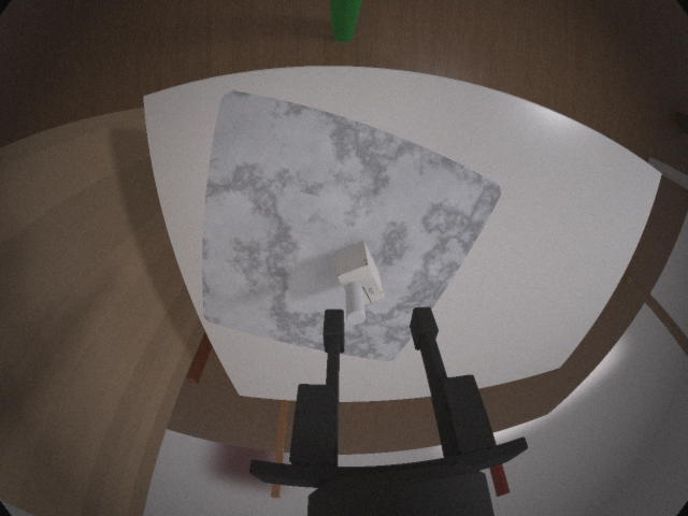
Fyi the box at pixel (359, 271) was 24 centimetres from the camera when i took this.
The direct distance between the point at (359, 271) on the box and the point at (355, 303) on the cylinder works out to 3.4 centimetres.
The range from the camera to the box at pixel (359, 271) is 24 centimetres.
